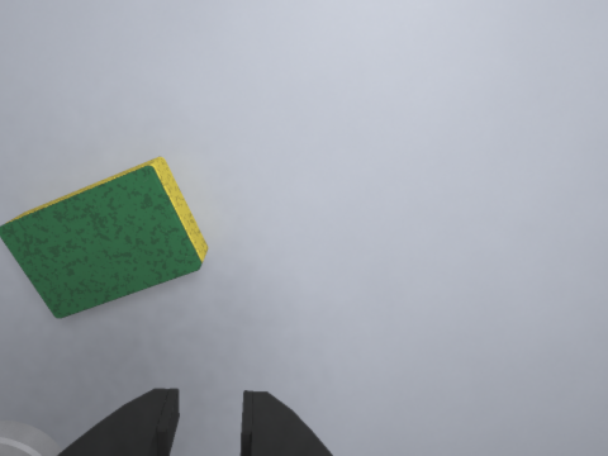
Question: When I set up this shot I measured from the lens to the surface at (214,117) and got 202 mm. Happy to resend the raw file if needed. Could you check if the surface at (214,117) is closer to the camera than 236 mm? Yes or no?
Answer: yes

